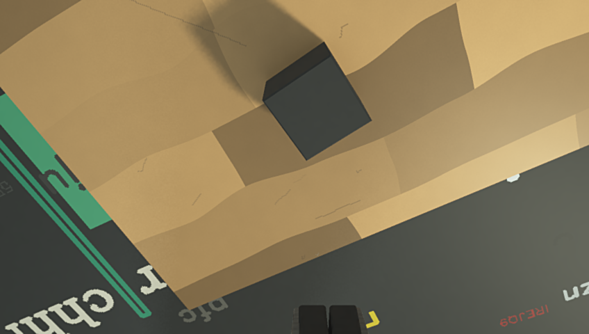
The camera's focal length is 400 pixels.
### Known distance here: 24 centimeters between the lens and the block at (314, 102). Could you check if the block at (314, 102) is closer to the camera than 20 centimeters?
no

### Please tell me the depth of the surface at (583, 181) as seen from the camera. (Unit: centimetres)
32 centimeters

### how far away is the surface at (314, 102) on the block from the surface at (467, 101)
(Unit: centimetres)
12 centimeters

